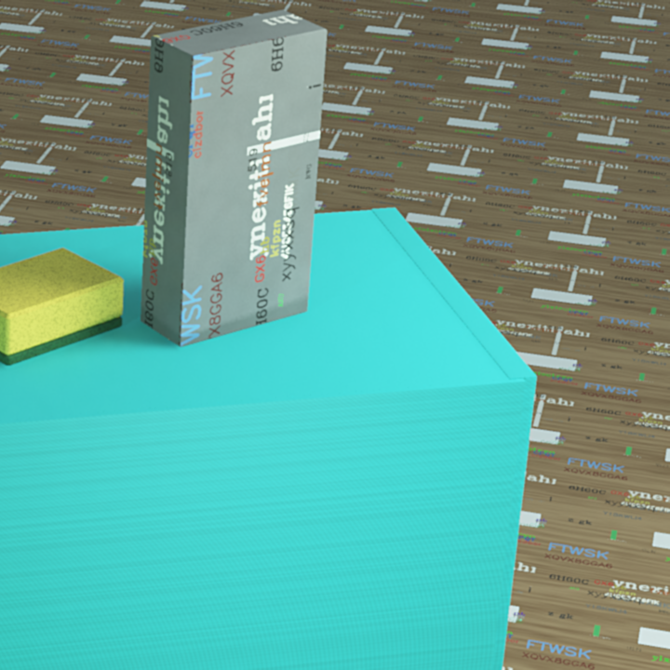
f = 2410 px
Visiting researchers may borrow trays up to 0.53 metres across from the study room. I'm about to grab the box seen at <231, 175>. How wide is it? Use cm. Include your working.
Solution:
Depth ≈ 136.8 cm
Edge pixels: (146, 175), (315, 181)
Span in pixels = √((315 − 146)² + (181 − 175)²) = 169 px
Physical span = depth × span in pixels / focal length = 136.8 × 169 / 2410 = 9.6 cm
